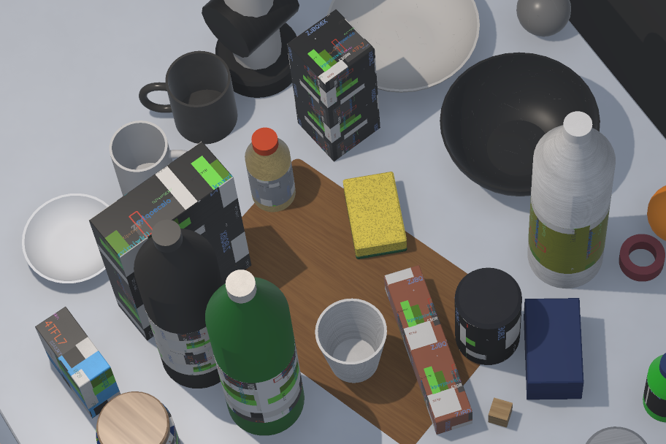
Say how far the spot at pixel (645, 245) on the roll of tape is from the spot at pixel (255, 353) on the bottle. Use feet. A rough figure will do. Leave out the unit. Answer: 2
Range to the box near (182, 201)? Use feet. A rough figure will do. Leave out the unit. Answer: 7
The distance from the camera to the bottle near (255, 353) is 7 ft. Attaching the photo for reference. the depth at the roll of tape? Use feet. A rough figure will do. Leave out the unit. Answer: 8
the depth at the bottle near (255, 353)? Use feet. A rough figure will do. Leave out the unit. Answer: 7
